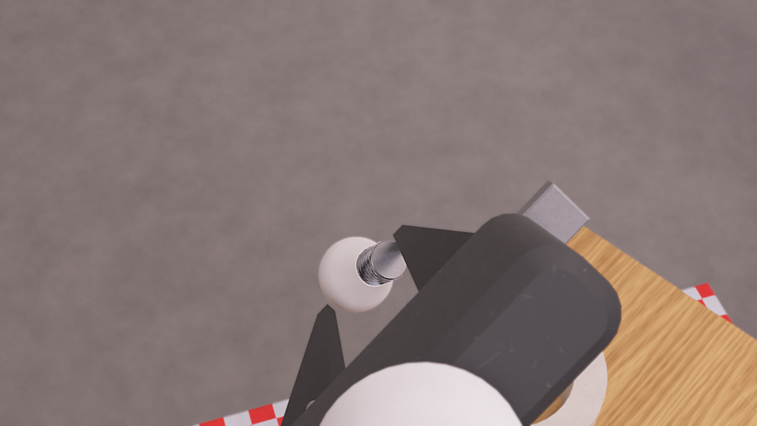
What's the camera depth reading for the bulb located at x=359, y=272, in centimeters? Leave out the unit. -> 35.9
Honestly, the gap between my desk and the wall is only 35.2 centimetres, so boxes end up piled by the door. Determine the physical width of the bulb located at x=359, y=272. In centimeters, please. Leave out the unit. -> 2.6
